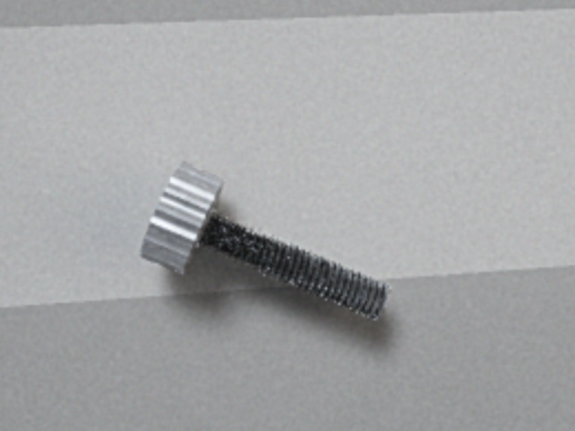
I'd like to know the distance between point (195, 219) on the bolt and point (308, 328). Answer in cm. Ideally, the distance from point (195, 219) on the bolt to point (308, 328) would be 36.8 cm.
2.3 cm
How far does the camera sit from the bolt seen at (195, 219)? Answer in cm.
7.9 cm
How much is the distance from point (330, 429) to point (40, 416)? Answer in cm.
3.7 cm
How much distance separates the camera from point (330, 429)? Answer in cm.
9.4 cm
